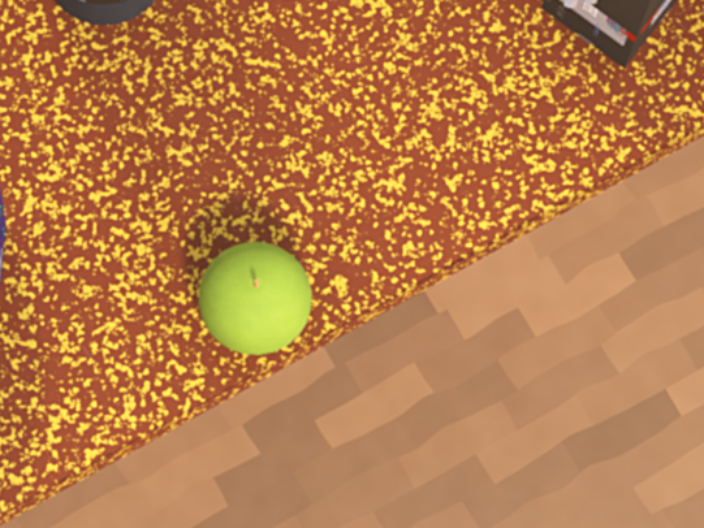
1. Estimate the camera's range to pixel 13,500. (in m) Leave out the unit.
2.18
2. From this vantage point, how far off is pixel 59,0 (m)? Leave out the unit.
2.25
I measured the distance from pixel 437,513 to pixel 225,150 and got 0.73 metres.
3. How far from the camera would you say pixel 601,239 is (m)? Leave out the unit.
2.96
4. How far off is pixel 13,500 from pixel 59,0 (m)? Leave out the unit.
0.31
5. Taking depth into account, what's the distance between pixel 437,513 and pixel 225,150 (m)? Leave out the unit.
0.73
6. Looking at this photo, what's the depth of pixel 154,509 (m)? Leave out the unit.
2.89
